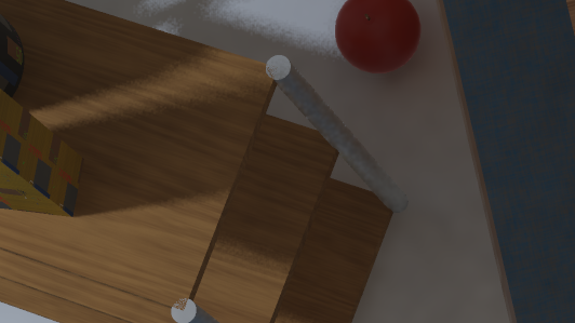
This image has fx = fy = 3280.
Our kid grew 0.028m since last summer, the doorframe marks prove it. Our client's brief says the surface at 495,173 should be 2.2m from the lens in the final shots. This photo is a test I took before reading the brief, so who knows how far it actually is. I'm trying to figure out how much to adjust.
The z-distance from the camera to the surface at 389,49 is 2.7m.
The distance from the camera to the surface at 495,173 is 3.3m.
